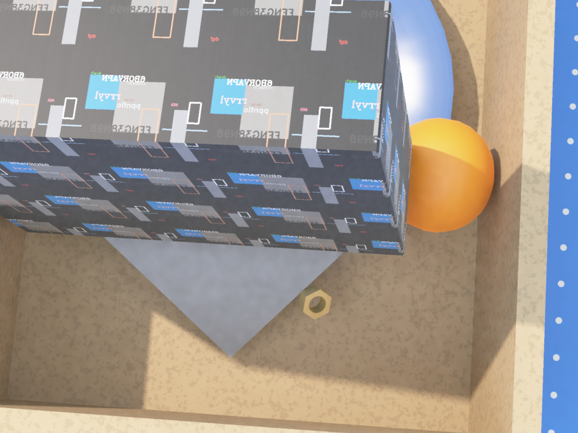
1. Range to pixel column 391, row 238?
50.5 cm
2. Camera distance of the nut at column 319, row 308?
59.3 cm
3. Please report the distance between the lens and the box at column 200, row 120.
39.6 cm
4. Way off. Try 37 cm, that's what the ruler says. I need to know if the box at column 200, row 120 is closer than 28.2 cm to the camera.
no
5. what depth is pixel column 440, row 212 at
51.4 cm
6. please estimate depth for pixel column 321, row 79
36.7 cm
